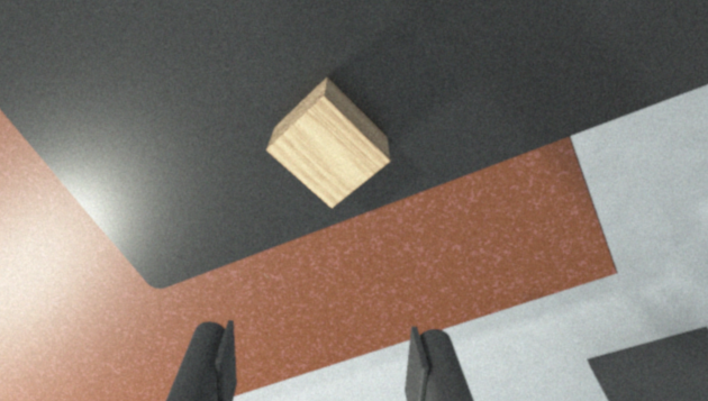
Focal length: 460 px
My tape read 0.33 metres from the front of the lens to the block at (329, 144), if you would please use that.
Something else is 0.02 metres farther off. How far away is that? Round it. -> 0.35 metres.
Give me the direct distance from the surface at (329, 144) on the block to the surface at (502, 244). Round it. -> 0.2 metres.
